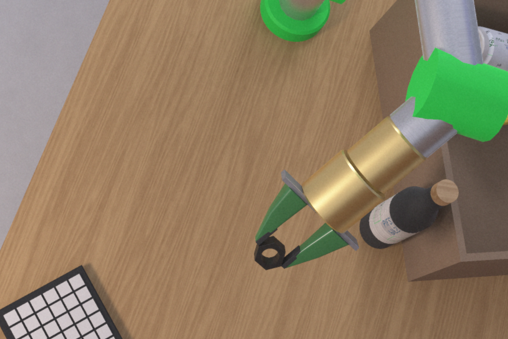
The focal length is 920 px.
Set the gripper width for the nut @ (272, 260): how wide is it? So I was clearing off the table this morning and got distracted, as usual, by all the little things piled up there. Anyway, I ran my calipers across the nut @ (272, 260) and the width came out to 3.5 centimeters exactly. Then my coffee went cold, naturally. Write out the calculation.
Real span = 3.5 cm (as stated)
So the width is 3.5 cm.
